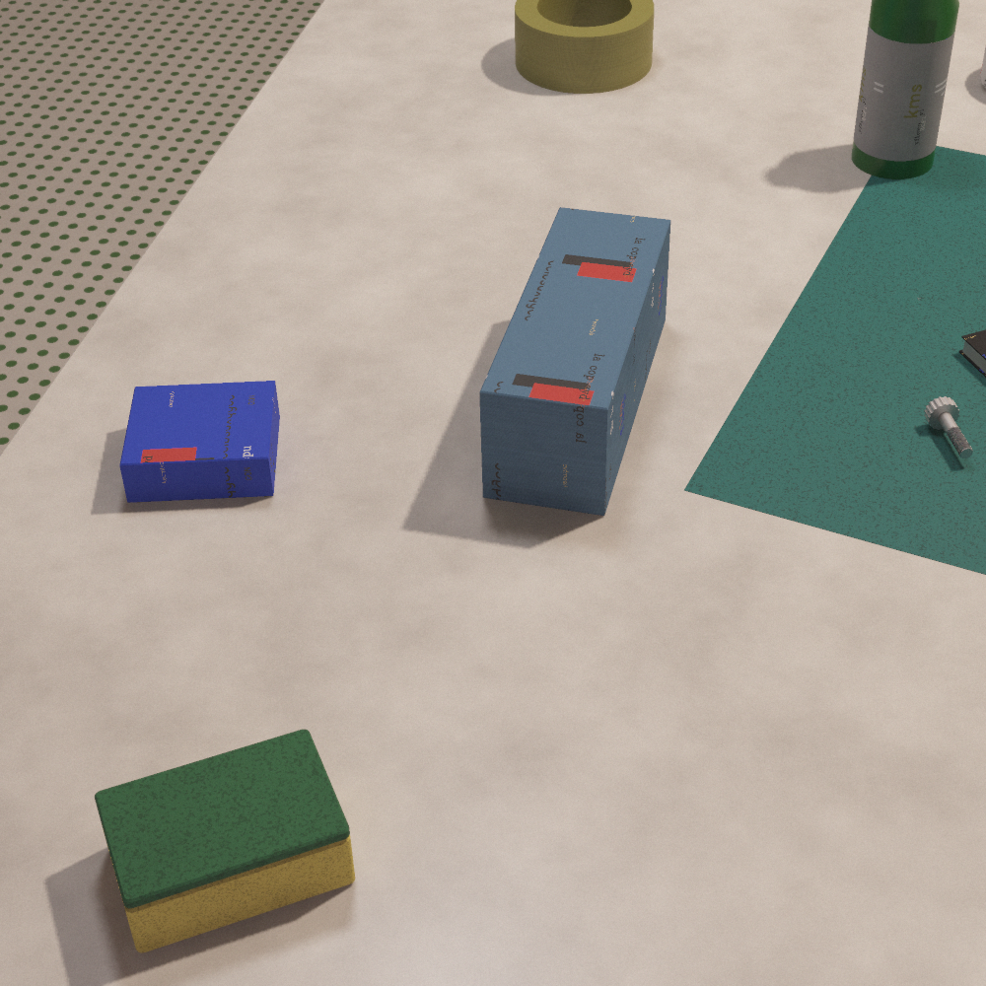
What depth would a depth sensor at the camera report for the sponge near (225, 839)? 0.732 m
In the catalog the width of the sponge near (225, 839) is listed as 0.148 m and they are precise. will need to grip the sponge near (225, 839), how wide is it 0.148 m
